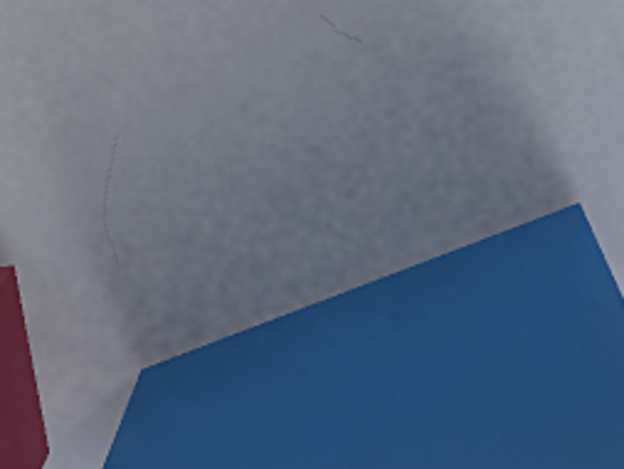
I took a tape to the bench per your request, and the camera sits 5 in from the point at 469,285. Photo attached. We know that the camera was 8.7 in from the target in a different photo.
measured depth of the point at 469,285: 5 in
